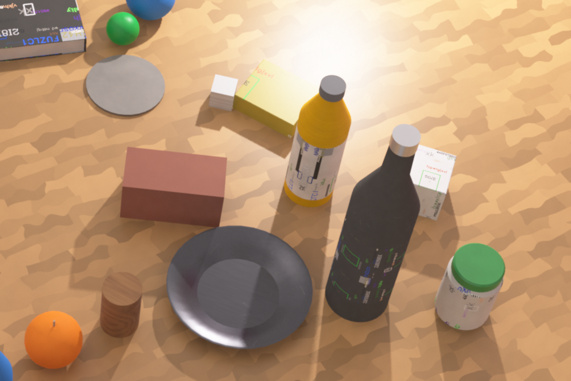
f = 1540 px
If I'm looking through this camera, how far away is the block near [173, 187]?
About 1.8 metres from the camera.

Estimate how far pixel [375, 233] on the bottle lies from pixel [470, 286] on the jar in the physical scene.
About 0.15 metres.

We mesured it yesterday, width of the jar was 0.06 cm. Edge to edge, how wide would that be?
0.06 cm can't be right. It looks like about 0.06 metres.

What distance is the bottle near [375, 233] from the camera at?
Depth: 1.66 metres.

